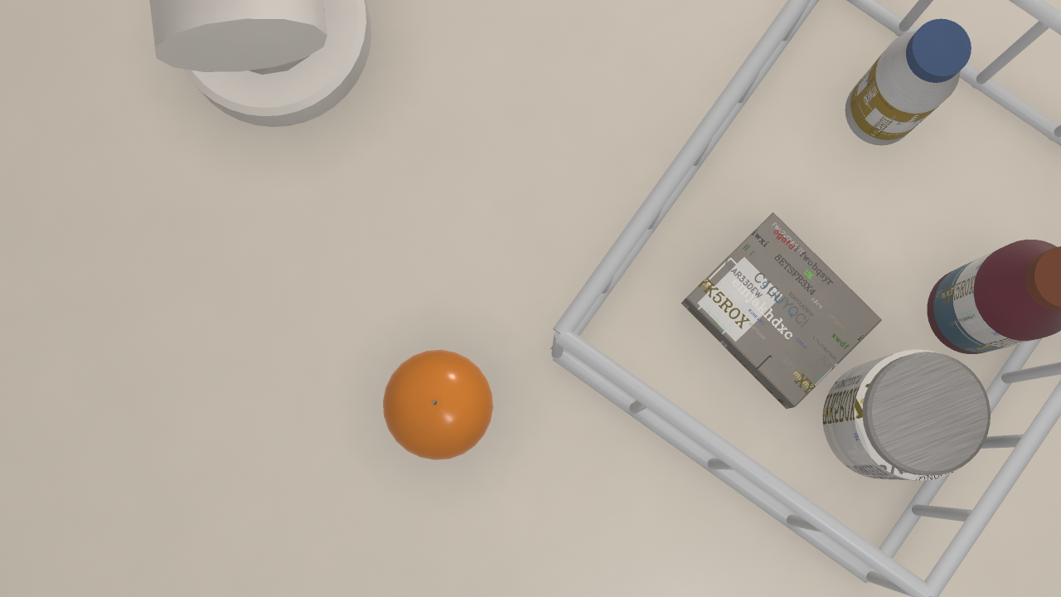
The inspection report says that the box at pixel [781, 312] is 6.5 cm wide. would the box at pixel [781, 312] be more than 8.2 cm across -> no
